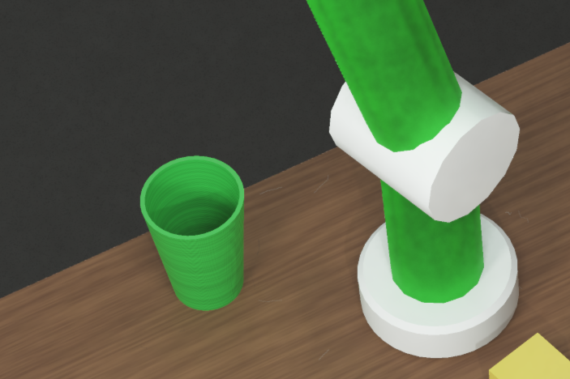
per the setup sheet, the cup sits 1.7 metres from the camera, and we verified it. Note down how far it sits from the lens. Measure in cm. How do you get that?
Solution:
Distance = 170.0 cm (as stated)
Answer: 170.0 cm
